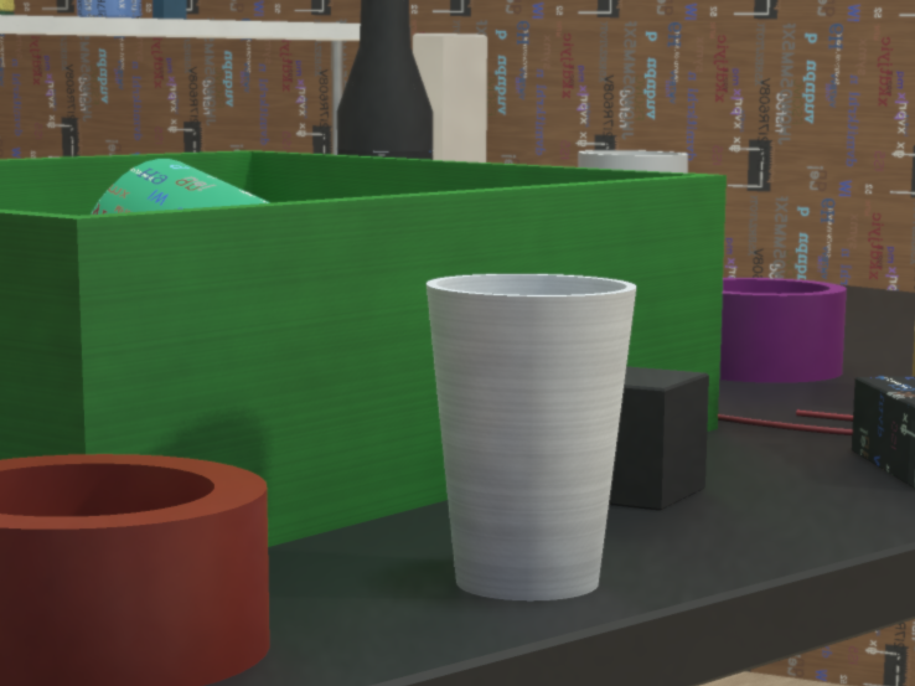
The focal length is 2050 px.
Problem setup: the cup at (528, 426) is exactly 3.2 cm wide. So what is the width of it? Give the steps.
Real size = 3.2 cm (your figure)
So the width is 3.2 cm.
